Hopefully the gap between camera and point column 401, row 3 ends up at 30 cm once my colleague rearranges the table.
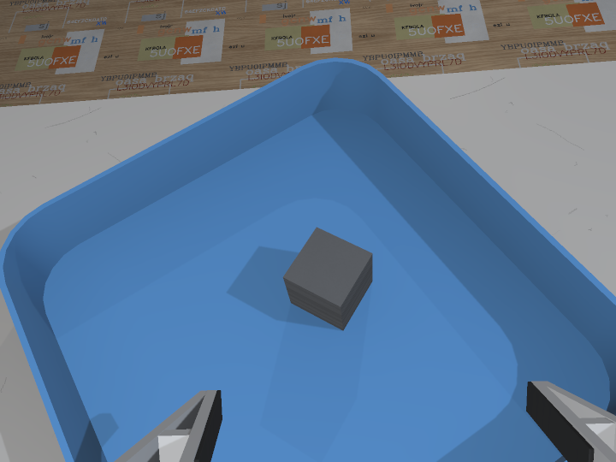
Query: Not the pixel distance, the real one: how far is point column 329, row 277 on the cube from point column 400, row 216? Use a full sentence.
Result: Measured in 3D, the distance from point column 329, row 277 on the cube to point column 400, row 216 is 6.6 cm.
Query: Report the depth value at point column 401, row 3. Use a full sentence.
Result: Point column 401, row 3 sits 129.6 cm from the camera.
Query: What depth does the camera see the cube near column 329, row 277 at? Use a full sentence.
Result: The cube near column 329, row 277 is at a depth of 24.7 cm.
